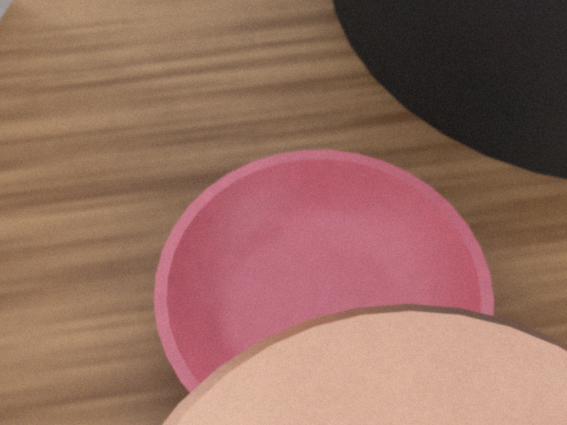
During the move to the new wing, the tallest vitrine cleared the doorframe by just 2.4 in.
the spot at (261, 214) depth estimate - 9.3 in
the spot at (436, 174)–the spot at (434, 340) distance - 5.7 in
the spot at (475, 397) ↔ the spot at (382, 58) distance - 6.5 in
